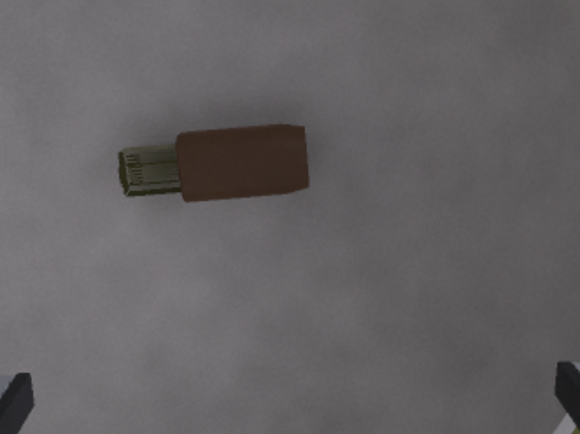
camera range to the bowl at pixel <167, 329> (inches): 8
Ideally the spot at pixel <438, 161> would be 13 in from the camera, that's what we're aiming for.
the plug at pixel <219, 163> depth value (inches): 7
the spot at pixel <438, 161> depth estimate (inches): 7
